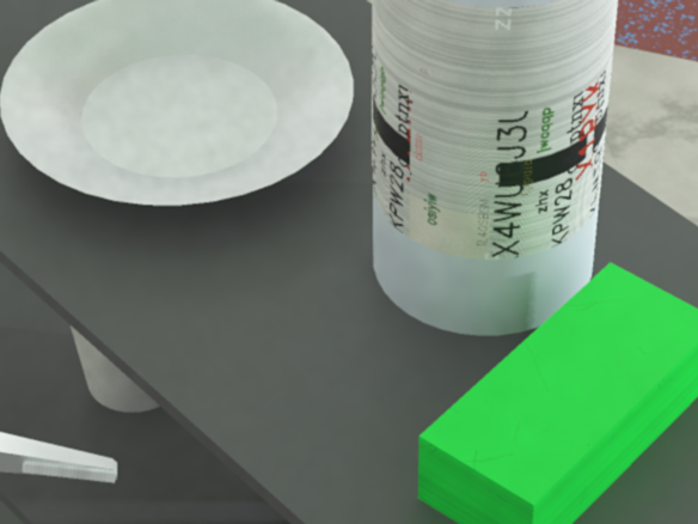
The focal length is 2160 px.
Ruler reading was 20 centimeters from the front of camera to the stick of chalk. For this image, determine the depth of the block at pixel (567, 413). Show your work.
True size: about 5.8 cm
Edges: (512, 352), (627, 467)
Size in the image = sqrt((627 - 512)^2 + (467 - 352)^2) = 163 px
Distance = focal length * true size / size in the image = 2160 * 5.8 / 163 = 76.9 cm
